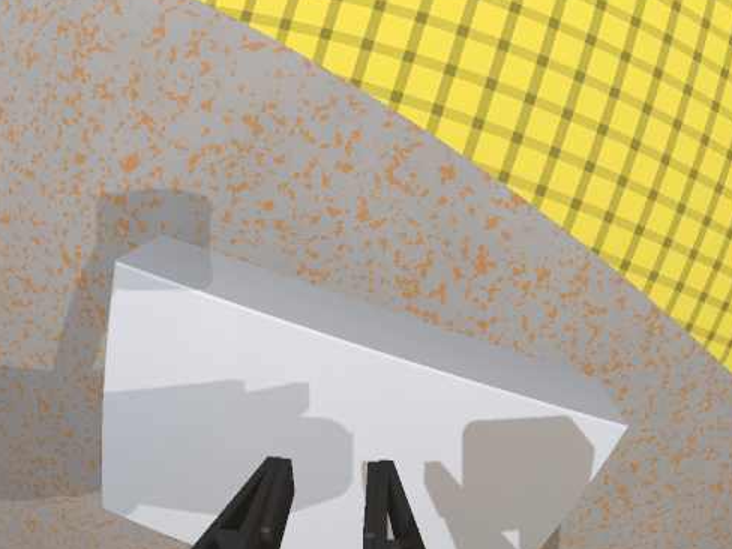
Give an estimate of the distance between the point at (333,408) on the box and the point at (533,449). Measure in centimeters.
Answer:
6.2 centimetres.
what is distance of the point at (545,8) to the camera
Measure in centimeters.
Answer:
12.9 centimetres.
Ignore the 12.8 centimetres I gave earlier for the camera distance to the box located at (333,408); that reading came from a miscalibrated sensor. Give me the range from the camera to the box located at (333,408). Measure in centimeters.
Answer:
13.6 centimetres.
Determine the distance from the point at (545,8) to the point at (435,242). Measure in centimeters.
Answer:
8.2 centimetres.
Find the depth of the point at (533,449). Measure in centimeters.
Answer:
13.8 centimetres.
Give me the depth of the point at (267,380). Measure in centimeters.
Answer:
13.5 centimetres.
